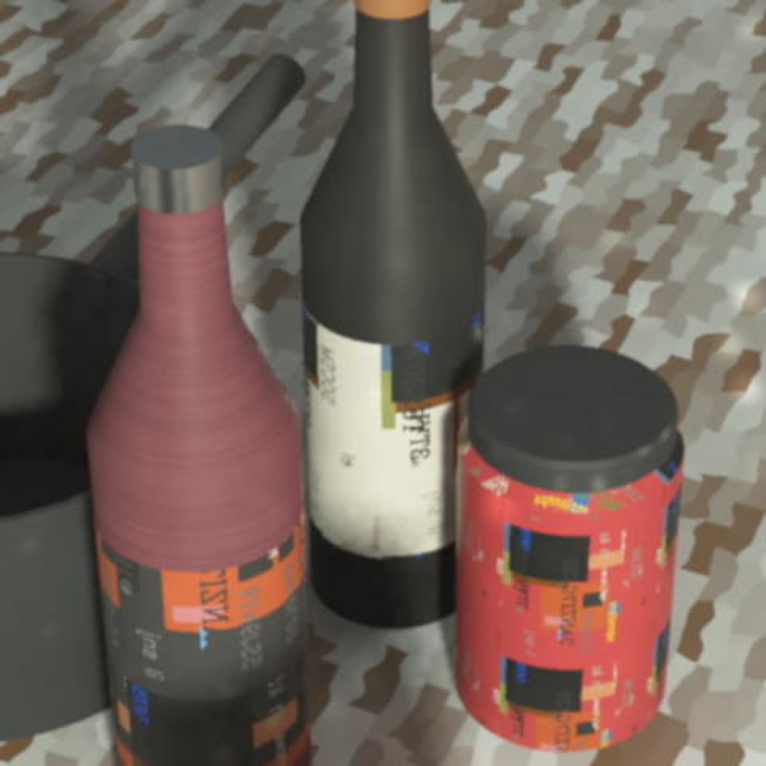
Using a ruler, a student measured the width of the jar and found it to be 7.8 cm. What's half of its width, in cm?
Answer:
That would be 3.9 cm.
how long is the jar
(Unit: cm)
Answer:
14.9 cm.
